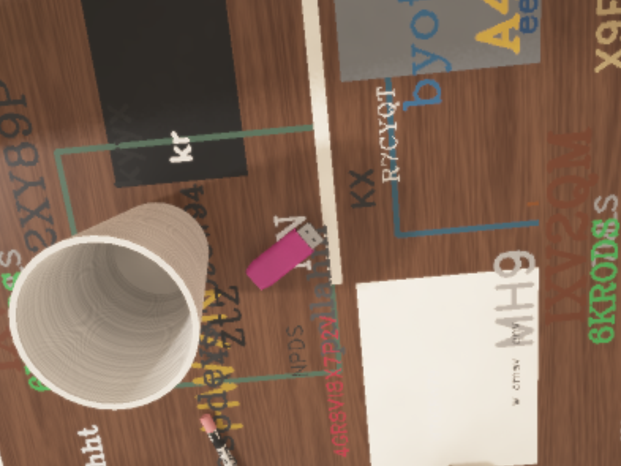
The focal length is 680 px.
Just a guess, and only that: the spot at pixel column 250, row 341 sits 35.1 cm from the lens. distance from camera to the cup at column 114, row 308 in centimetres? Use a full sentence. The cup at column 114, row 308 sits 38.2 cm from the camera.
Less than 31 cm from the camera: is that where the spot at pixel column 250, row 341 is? nope
